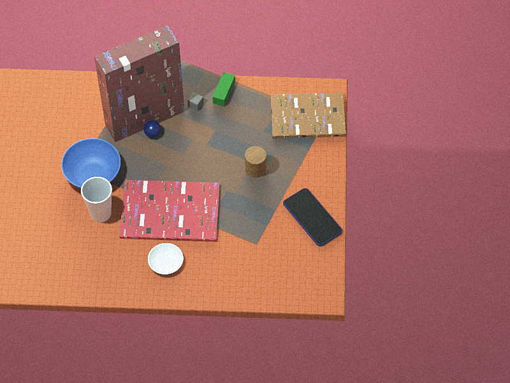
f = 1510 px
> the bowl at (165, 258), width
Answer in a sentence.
For the bowl at (165, 258), the width is 0.08 meters.
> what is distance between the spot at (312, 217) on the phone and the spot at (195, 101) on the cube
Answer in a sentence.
The Euclidean distance from the spot at (312, 217) on the phone to the spot at (195, 101) on the cube measures 0.42 meters.
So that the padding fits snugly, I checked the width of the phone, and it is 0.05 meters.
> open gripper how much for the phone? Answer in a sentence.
The physical width of the phone comes out to 0.05 meters.
